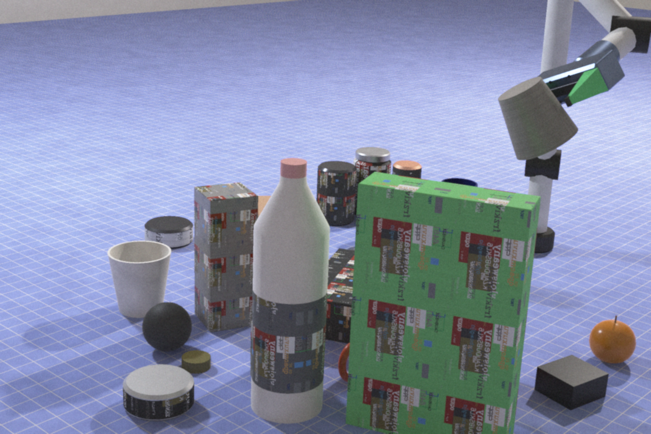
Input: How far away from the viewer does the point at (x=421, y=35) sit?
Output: 428.9 cm
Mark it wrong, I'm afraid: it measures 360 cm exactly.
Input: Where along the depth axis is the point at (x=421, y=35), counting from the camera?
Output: 360 cm
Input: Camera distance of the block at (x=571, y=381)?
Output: 100.8 cm
